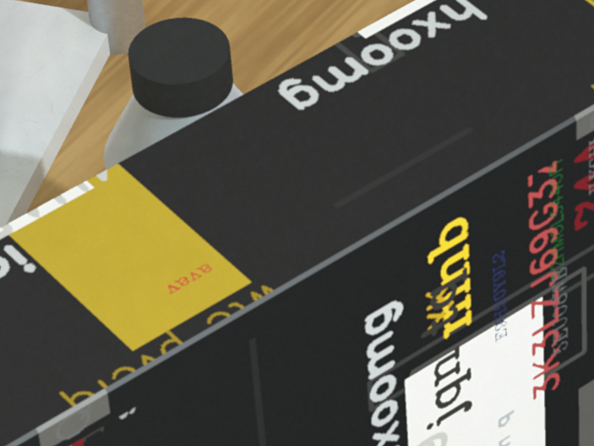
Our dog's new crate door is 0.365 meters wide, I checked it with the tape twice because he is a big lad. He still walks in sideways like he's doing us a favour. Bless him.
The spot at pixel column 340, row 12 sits 1.253 meters from the camera.
